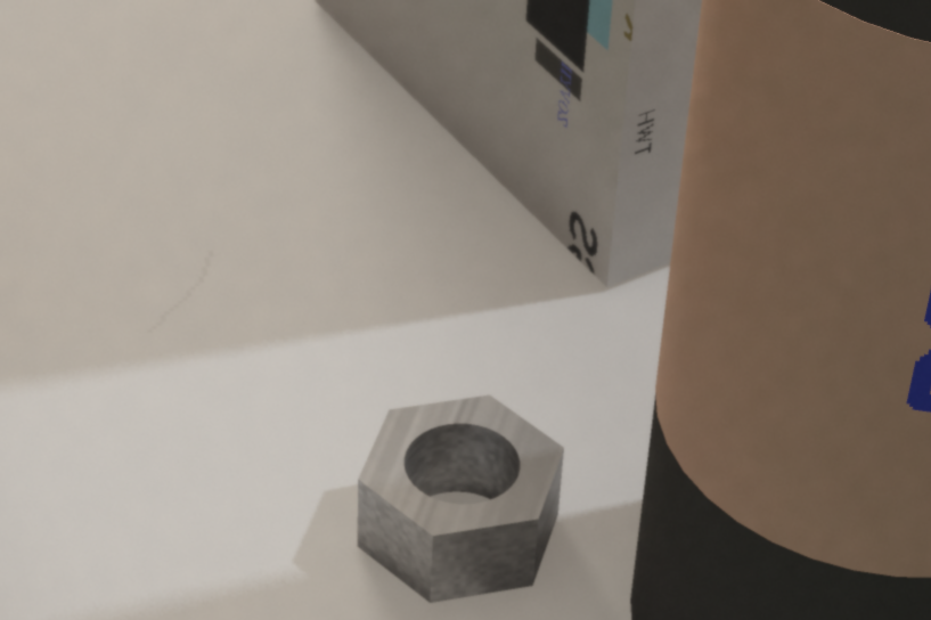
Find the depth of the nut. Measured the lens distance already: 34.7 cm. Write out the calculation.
Depth ≈ 34.7 cm (as stated)
So the depth is 34.7 cm.
